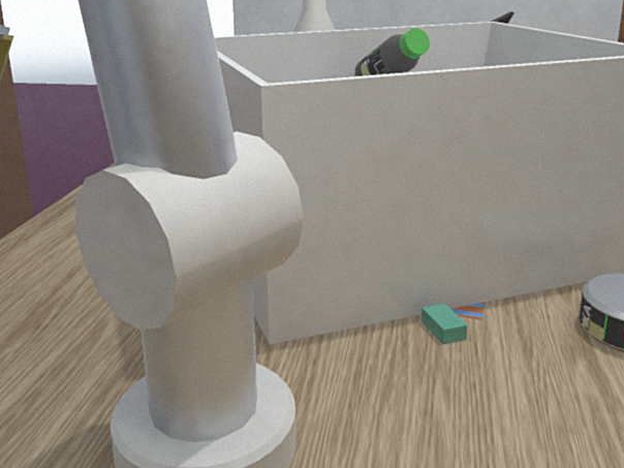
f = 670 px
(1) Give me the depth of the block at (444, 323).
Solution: The block at (444, 323) sits about 56.6 centimetres away.
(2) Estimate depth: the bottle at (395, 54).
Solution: Approximately 73.3 centimetres.
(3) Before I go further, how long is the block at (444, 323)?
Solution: About 4 centimetres.
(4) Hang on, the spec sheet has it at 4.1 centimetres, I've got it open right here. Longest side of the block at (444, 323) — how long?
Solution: 4.1 centimetres end to end.
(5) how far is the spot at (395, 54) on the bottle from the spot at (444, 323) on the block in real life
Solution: Straight line: 31 centimetres.
